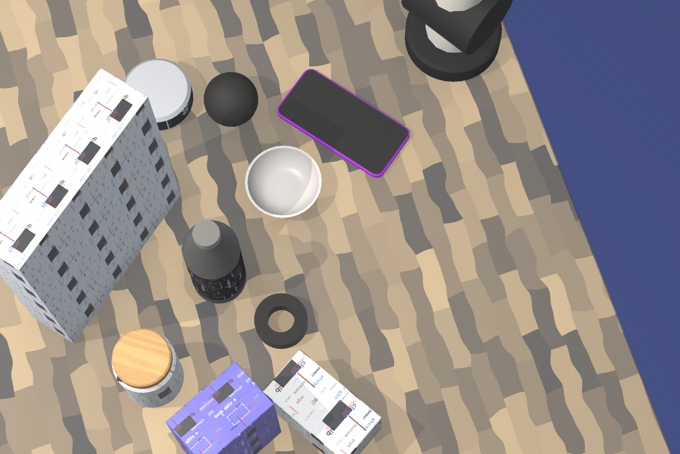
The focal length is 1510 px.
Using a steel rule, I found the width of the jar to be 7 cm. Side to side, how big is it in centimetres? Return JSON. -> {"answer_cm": 7}
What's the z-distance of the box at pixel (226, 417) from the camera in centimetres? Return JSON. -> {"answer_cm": 157}
